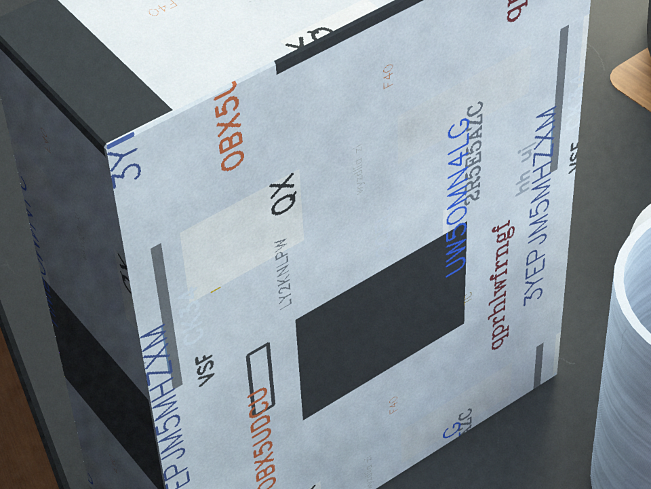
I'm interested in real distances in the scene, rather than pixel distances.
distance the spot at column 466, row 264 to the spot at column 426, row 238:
28 mm.
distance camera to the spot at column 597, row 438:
594 mm.
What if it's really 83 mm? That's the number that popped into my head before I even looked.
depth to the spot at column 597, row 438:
594 mm.
